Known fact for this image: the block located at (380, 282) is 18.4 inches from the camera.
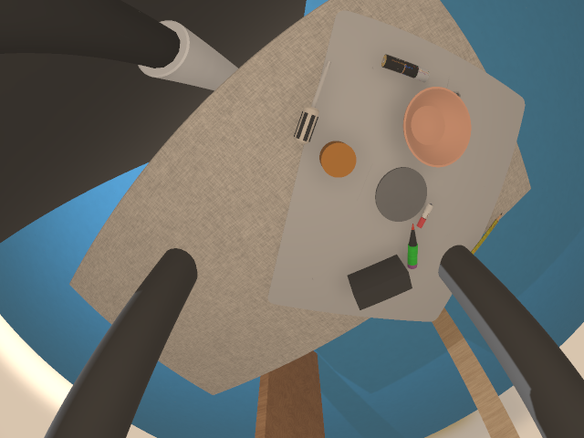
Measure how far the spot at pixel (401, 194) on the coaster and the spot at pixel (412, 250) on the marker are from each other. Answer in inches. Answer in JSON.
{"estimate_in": 4.6}

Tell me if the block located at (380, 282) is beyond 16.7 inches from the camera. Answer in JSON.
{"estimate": true}

